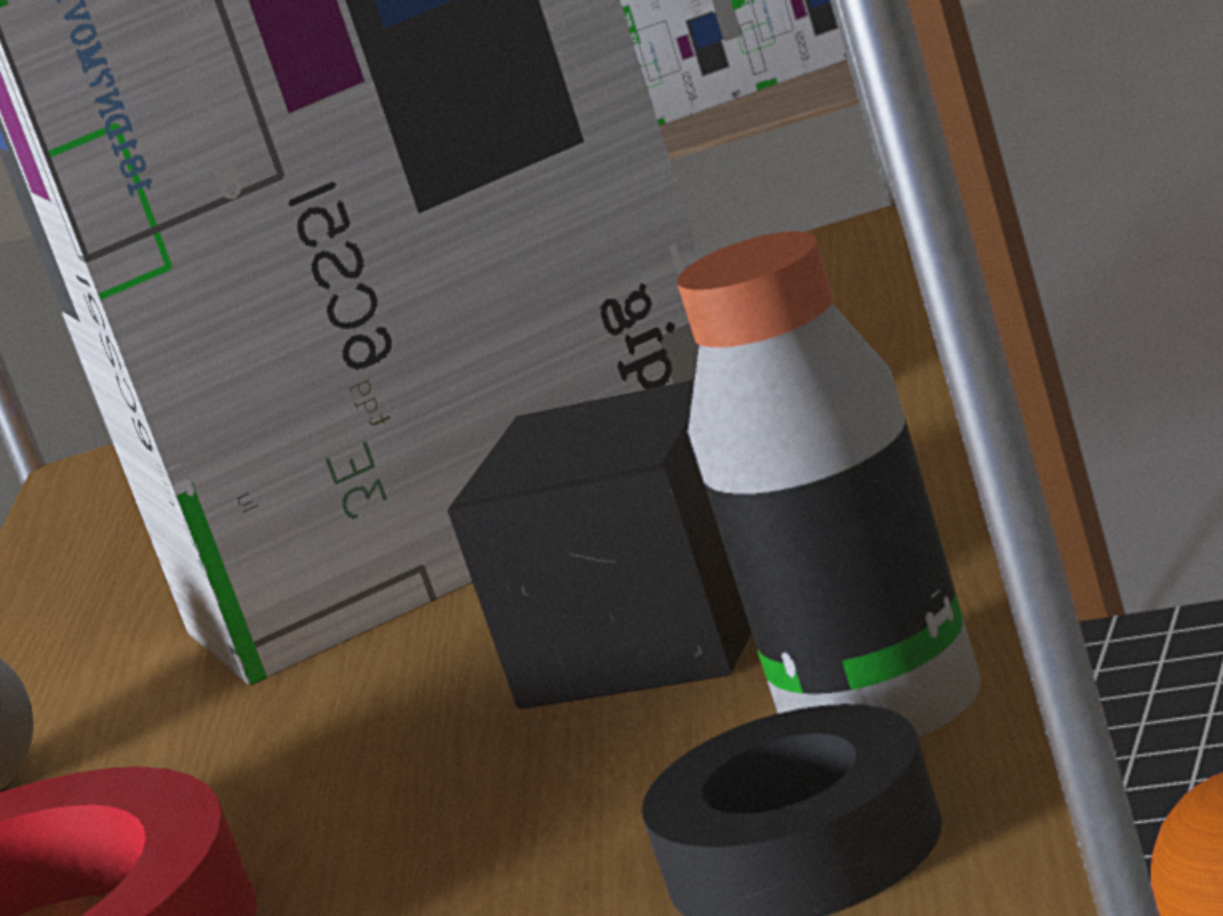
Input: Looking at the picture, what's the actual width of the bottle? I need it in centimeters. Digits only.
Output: 4.3
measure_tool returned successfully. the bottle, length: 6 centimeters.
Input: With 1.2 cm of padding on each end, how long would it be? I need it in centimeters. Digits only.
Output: 8.4
